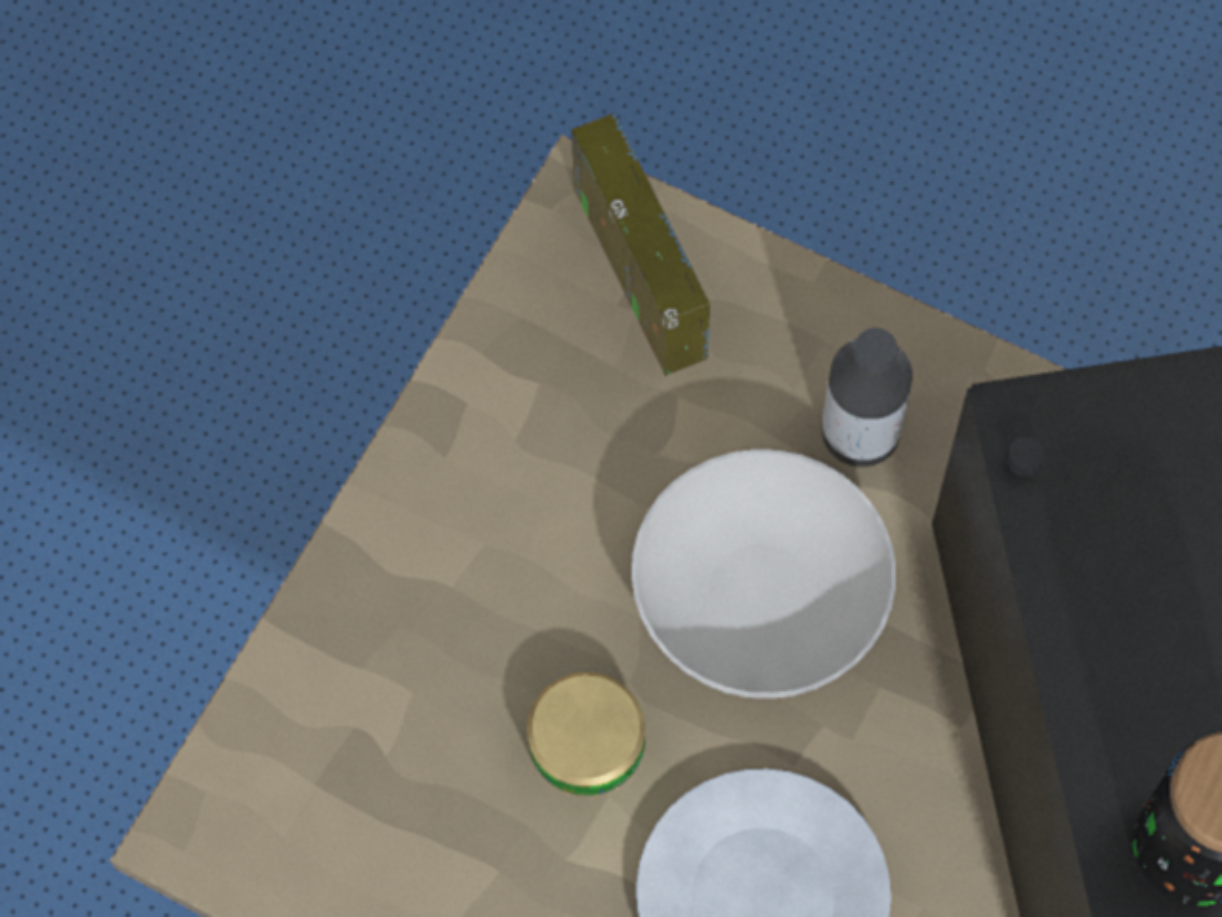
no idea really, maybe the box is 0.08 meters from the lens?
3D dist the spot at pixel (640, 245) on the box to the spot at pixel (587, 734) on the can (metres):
0.37
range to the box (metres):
1.99
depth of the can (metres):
1.9
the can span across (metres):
0.08
